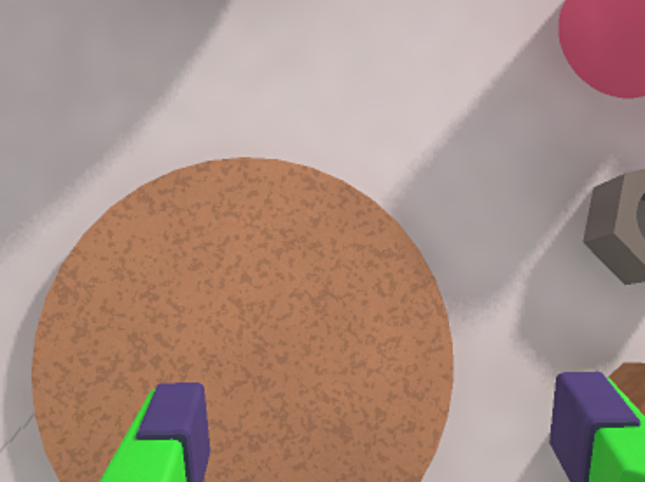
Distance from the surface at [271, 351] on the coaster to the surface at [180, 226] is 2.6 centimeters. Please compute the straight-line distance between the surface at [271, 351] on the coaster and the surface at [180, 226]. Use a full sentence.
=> Measured point to point, the surface at [271, 351] on the coaster and the surface at [180, 226] are 2.6 centimeters apart.
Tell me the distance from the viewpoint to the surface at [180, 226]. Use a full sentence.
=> The z-distance from the camera to the surface at [180, 226] is 11 centimeters.
